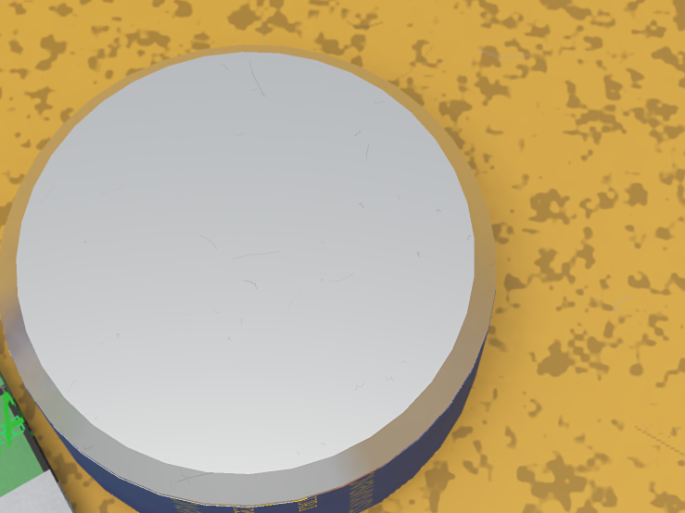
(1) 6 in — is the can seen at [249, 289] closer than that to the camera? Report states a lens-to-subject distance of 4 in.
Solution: Yes
